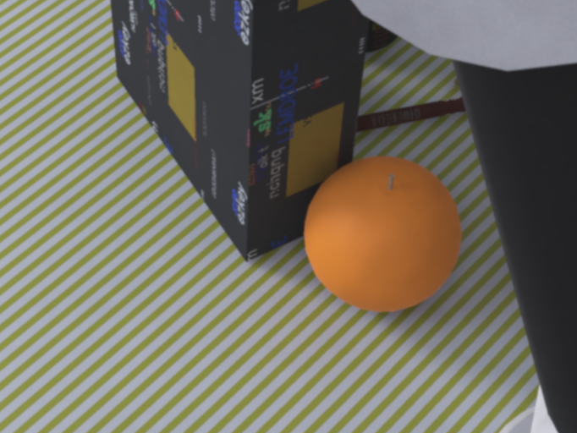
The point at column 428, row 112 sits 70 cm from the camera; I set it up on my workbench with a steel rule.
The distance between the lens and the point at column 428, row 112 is 70 cm.
